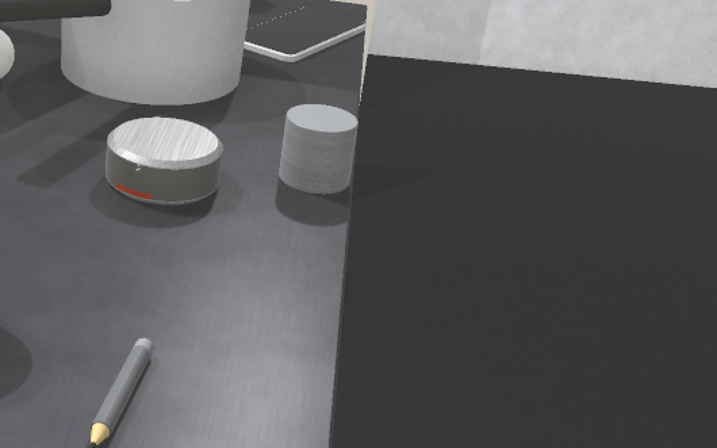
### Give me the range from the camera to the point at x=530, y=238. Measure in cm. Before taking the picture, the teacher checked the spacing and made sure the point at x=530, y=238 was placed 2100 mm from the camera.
210 centimeters.

